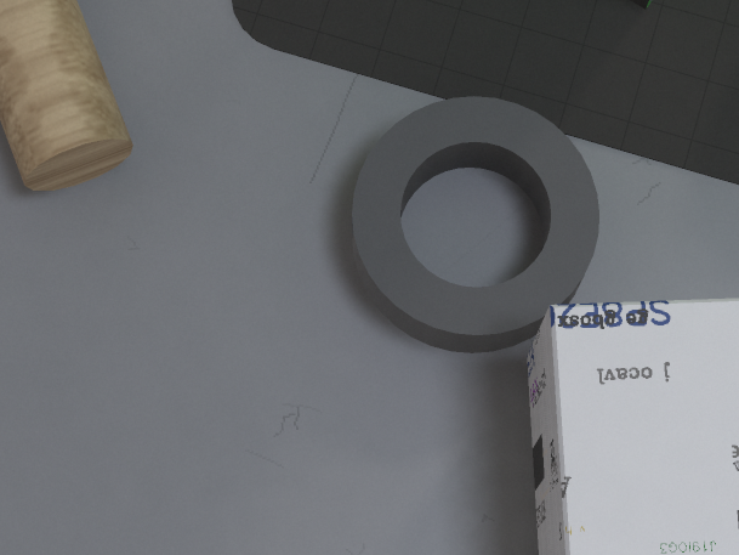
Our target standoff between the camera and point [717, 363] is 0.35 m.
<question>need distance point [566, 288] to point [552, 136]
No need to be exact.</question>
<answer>About 0.03 m apart.</answer>
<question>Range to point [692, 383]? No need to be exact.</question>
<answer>About 0.37 m from the camera.</answer>
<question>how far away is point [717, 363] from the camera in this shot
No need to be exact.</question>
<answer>That's 0.37 m.</answer>
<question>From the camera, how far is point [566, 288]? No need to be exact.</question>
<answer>Around 0.41 m.</answer>
